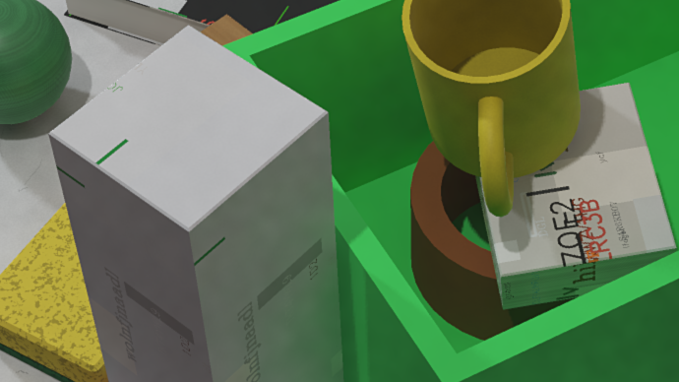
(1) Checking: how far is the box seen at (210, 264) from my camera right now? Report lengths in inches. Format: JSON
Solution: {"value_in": 23.5}
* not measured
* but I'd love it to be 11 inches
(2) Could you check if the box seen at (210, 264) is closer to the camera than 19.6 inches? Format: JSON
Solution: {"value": false}
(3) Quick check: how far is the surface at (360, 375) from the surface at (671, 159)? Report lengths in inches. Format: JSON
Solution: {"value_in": 8.5}
